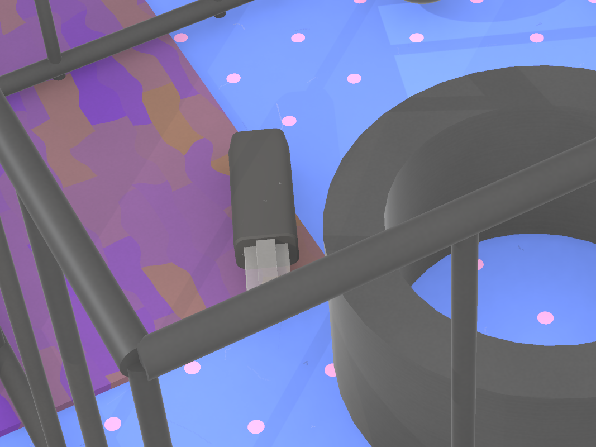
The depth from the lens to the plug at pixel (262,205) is 0.457 m.
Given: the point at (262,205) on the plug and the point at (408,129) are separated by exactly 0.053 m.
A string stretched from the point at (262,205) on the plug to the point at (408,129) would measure 0.053 m.
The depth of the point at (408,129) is 0.42 m.
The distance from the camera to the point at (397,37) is 0.518 m.
